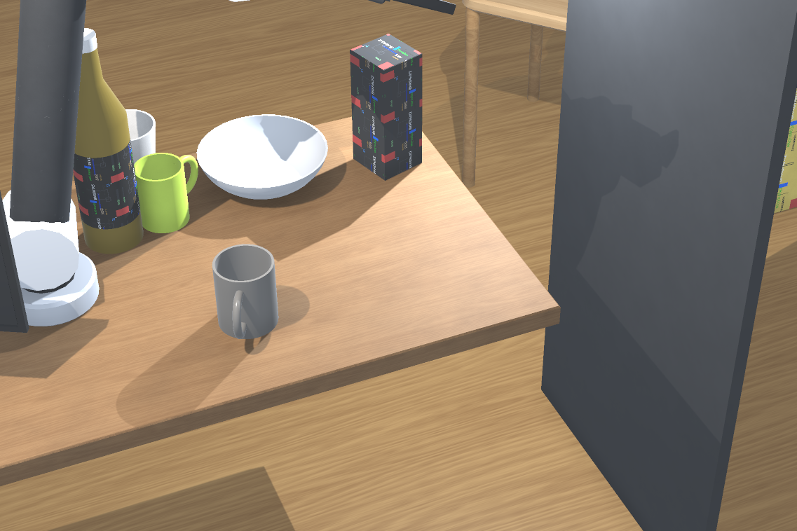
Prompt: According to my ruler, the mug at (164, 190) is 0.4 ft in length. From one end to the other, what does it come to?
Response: 0.4 ft.

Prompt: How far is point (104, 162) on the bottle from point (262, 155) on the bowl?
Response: About 1.2 ft.

